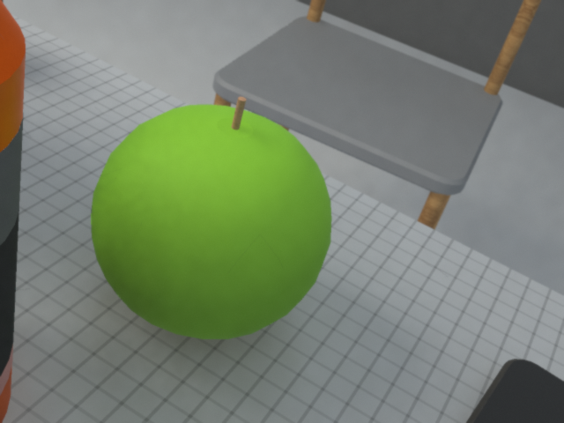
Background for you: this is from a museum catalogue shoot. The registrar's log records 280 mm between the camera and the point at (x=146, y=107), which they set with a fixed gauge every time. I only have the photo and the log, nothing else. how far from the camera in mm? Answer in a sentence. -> The distance from the camera to the point at (x=146, y=107) is 280 mm.
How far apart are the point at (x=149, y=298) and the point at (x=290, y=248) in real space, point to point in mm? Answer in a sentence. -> The point at (x=149, y=298) and the point at (x=290, y=248) are 34 mm apart.
